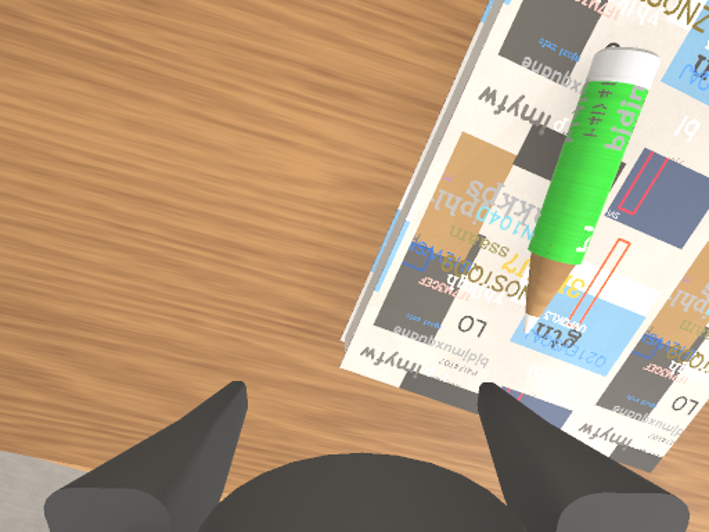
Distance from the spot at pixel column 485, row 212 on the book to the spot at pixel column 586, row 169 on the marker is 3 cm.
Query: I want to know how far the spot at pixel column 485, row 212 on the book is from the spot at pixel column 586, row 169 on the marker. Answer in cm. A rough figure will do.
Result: 3 cm
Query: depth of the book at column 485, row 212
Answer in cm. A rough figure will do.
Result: 13 cm
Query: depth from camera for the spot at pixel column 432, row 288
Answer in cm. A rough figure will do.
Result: 14 cm
